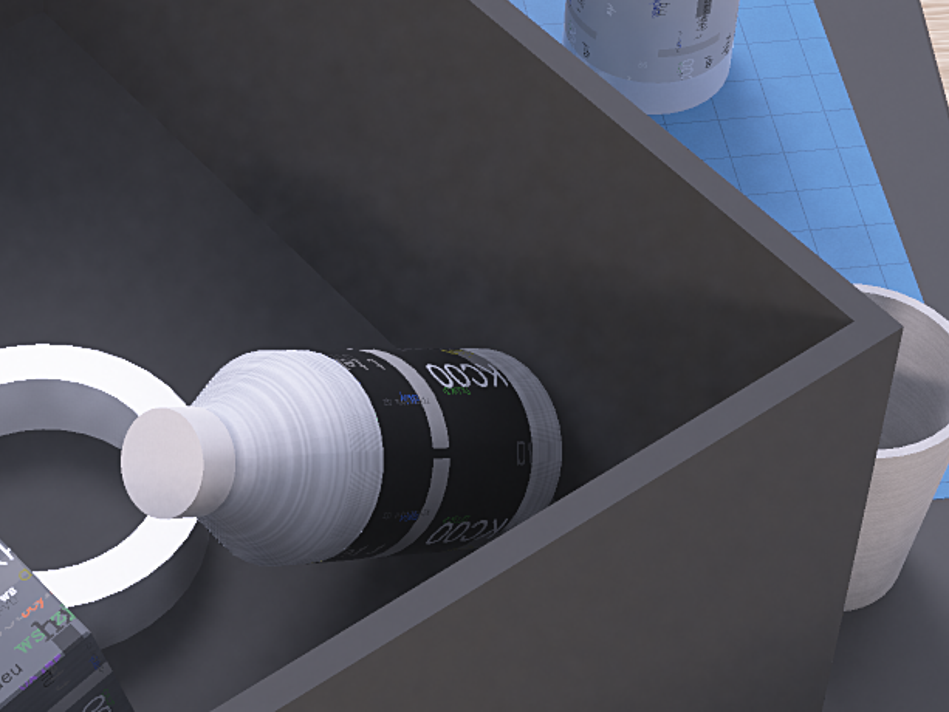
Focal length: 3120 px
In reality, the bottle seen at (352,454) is 6 cm wide.
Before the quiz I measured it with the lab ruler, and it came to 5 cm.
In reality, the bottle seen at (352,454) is 5 cm wide.
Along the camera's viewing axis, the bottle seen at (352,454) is 73 cm out.
